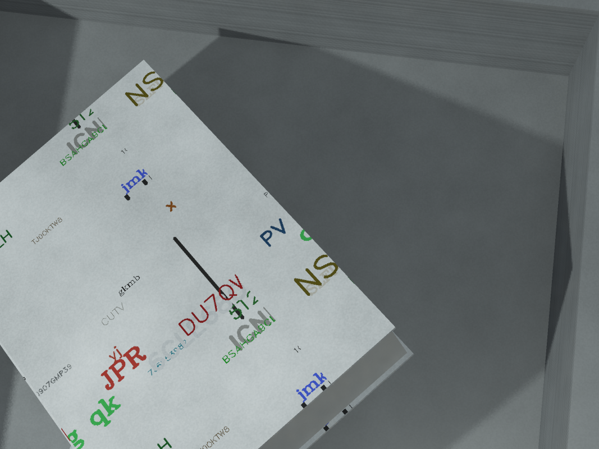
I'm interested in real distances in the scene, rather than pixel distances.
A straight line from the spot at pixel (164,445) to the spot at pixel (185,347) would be 1.5 in long.
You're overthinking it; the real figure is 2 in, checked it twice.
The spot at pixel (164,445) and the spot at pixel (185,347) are 2 in apart.
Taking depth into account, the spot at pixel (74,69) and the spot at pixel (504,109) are 10.2 in apart.
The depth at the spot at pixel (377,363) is 26.8 in.
